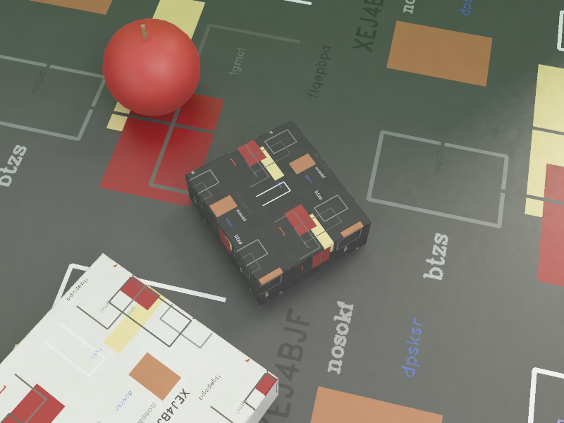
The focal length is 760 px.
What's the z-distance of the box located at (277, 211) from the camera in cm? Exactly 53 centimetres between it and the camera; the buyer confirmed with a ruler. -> 53 centimetres.
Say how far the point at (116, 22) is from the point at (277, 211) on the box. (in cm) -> About 25.3 centimetres.
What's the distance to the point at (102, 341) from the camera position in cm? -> About 47.9 centimetres.
